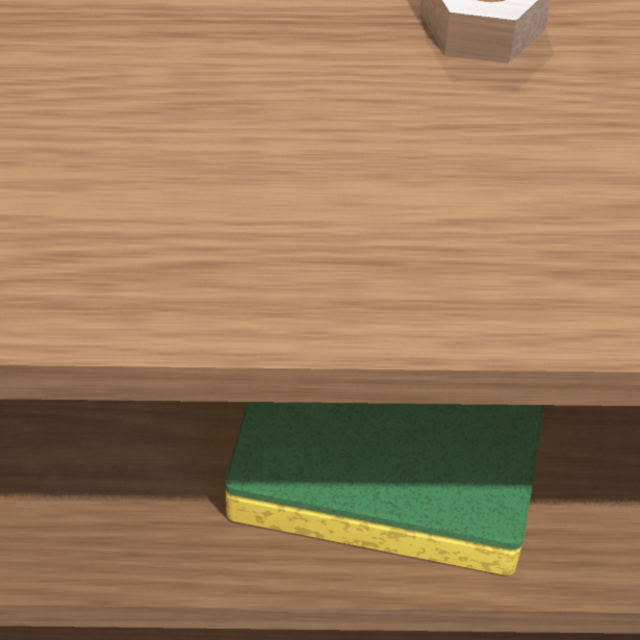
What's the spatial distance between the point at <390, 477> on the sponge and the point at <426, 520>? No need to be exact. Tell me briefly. 2 cm or so.
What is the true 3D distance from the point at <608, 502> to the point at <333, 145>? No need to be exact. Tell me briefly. Roughly 17 cm in a straight line.
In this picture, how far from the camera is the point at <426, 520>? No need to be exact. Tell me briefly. Somewhere near 51 cm.
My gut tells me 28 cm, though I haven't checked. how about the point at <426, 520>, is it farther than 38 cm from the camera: yes
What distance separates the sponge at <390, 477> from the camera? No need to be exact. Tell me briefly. I'd estimate 52 cm.
